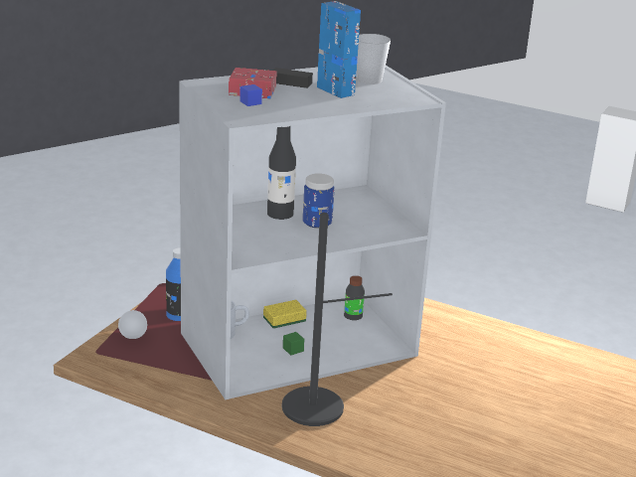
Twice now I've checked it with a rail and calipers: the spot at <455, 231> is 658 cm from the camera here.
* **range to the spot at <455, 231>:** 658 cm.
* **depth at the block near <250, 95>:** 272 cm.
